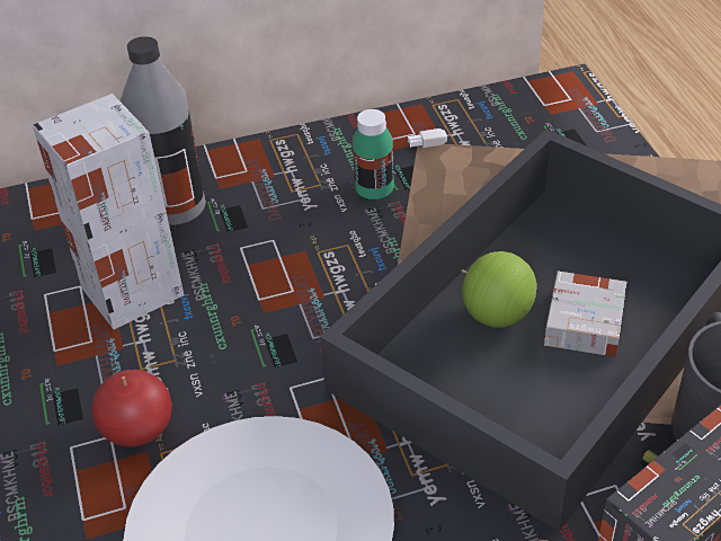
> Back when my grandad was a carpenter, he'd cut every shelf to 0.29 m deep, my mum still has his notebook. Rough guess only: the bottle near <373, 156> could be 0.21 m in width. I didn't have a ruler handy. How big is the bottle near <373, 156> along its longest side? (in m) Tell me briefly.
close to 0.103 m
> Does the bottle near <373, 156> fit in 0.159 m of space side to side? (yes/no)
Yes.
